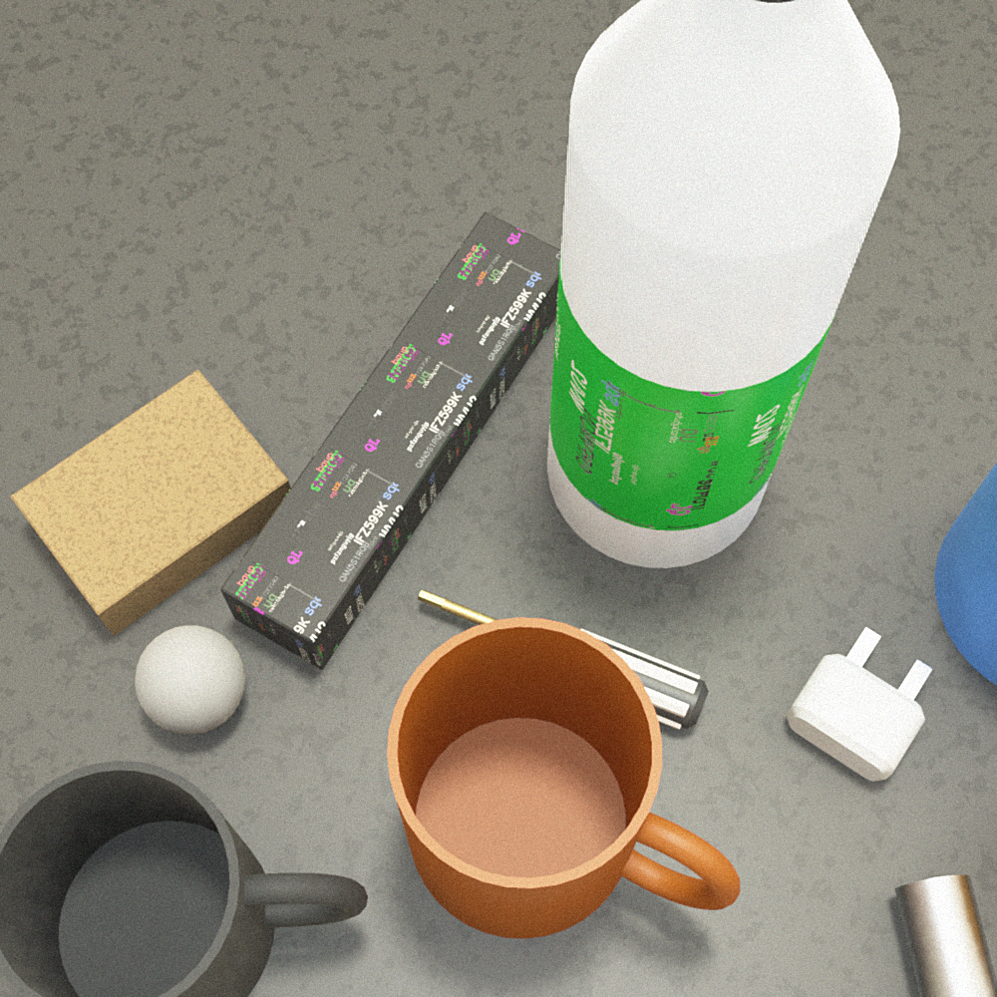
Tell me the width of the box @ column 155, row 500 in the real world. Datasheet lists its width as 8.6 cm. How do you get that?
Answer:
Physical span ≈ 8.6 cm (your figure)
So the width is 8.6 cm.
